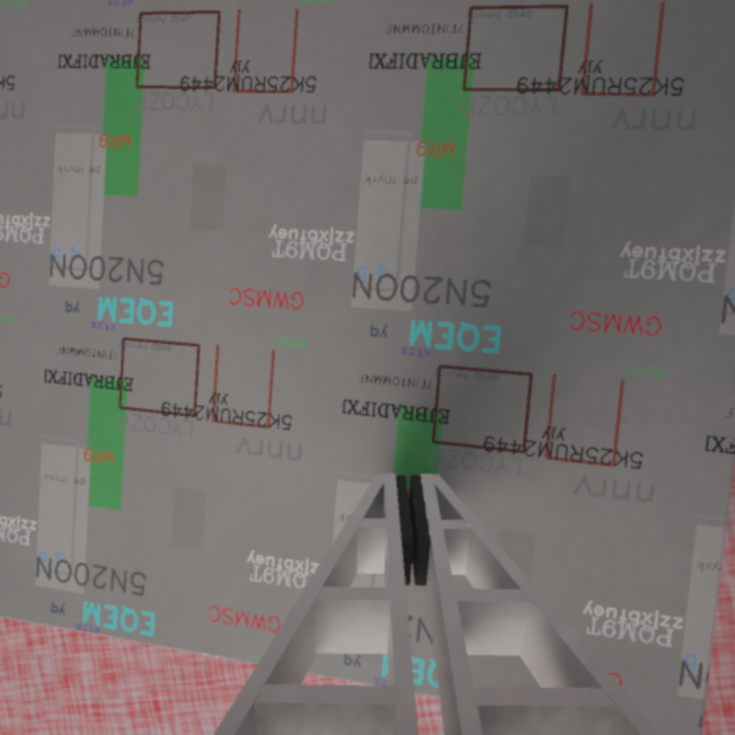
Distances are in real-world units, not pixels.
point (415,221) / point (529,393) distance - 4.2 cm
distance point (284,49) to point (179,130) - 2.8 cm
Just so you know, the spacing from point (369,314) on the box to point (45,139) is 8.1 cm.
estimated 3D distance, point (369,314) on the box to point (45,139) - 8.1 cm
